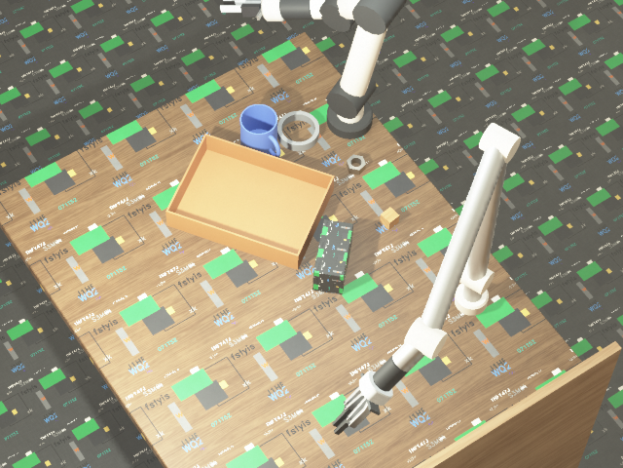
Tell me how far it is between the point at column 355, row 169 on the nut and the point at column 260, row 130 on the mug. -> 24 centimeters.
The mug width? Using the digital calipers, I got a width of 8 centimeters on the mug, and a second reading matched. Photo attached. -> 8 centimeters.
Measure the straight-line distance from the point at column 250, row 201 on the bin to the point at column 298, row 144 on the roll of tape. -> 18 centimeters.
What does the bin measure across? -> 32 centimeters.
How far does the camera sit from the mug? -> 396 centimeters.
